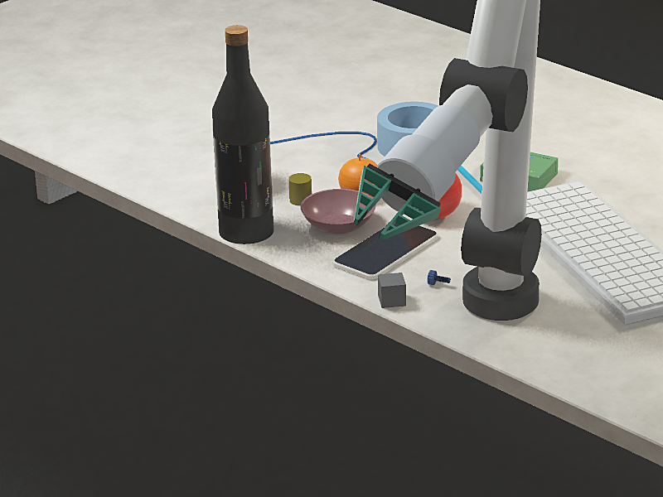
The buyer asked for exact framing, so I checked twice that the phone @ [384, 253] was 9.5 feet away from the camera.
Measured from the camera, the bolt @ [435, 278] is 9.3 feet away.
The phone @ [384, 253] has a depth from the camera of 9.5 feet.
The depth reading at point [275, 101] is 10.9 feet.
